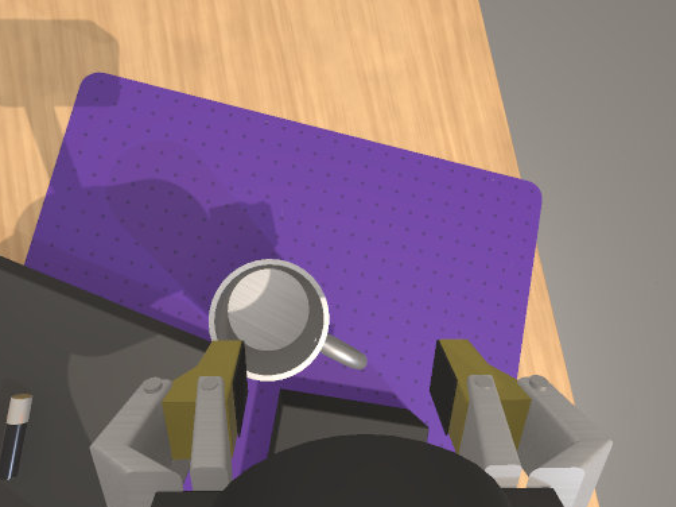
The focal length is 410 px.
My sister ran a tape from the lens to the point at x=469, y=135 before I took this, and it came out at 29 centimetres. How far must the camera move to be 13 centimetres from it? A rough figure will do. 16 centimetres
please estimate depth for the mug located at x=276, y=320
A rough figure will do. 25 centimetres
